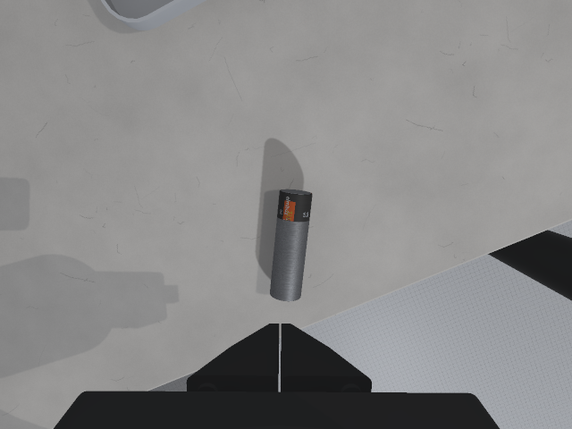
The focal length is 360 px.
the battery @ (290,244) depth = 22.5 cm
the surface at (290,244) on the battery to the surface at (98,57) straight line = 16.5 cm
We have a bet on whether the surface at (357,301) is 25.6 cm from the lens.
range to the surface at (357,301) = 25.5 cm
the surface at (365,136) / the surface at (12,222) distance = 24.2 cm
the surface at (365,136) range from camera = 23.2 cm
